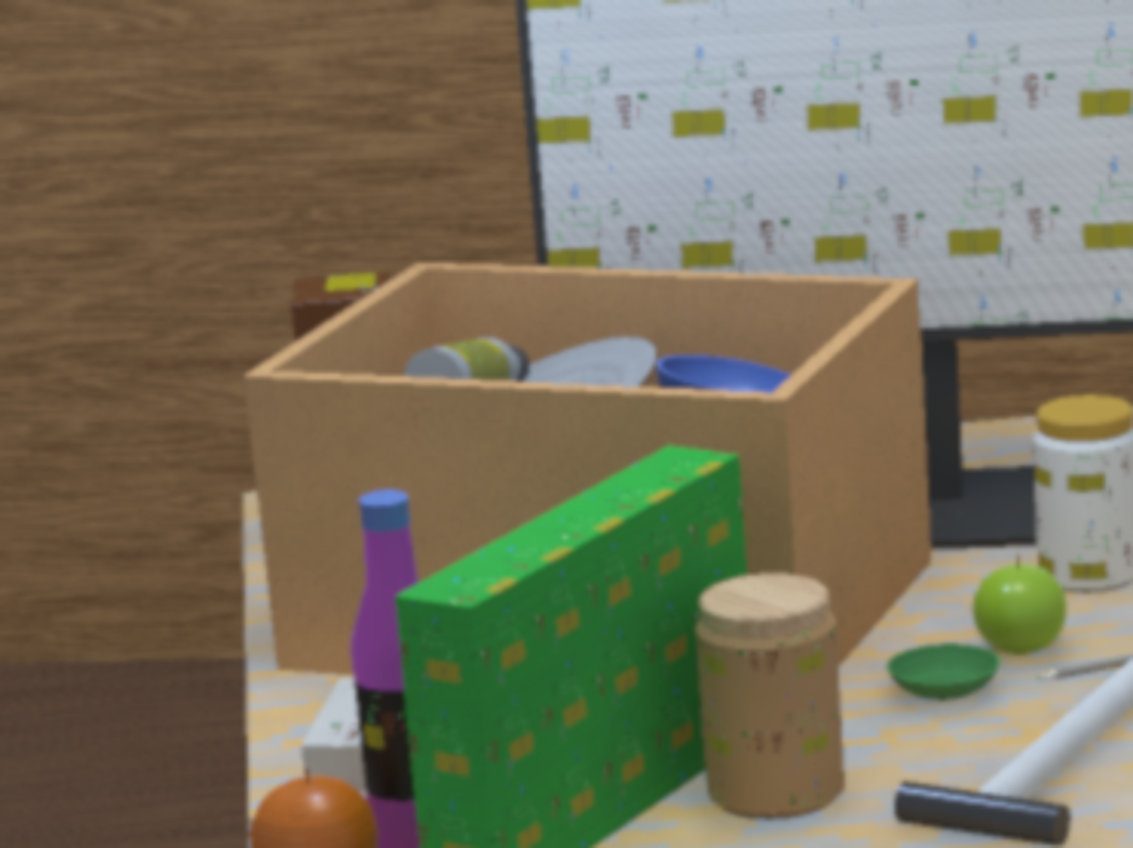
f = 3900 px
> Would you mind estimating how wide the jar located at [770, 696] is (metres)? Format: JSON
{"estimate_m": 0.09}
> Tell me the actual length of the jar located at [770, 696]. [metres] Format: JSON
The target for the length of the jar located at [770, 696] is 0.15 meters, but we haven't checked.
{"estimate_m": 0.16}
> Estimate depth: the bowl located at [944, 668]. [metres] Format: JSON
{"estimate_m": 2.7}
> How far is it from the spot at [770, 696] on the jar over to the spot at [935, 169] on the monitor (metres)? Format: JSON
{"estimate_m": 0.63}
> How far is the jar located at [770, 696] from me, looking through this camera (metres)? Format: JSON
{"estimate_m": 2.45}
